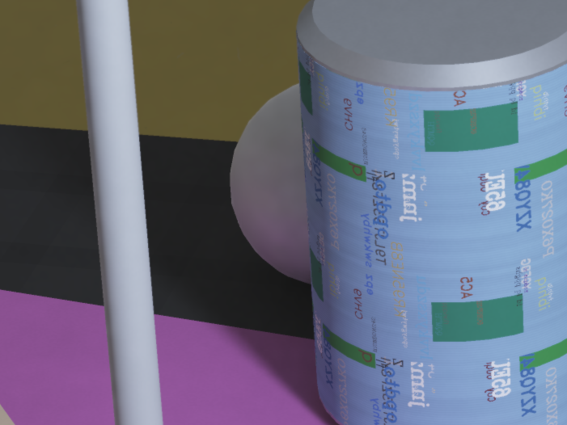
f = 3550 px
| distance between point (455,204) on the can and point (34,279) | 0.177 m |
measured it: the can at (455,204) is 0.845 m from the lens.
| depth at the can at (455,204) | 0.845 m |
